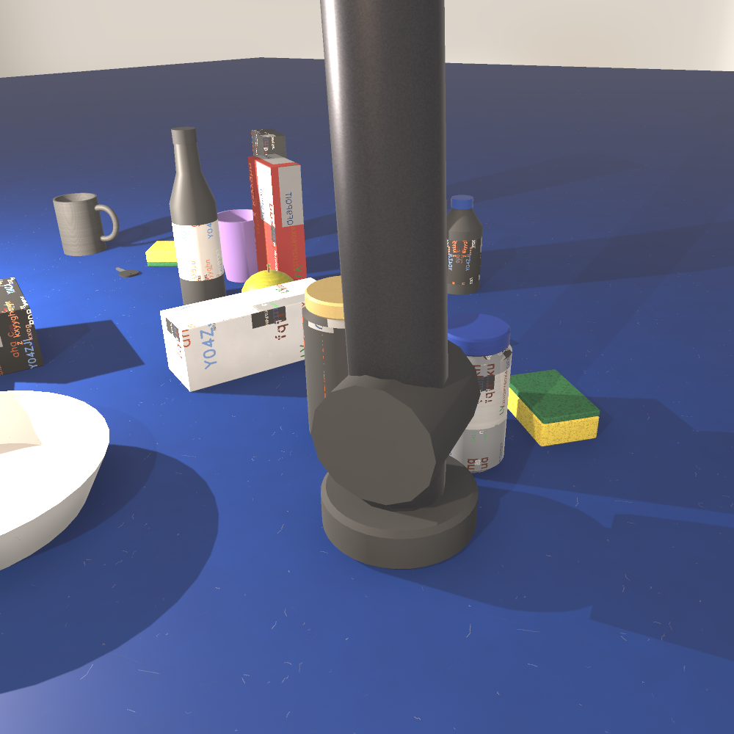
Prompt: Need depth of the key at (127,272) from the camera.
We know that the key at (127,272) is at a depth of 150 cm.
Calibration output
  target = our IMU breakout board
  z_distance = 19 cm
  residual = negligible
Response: The depth is 150 cm.

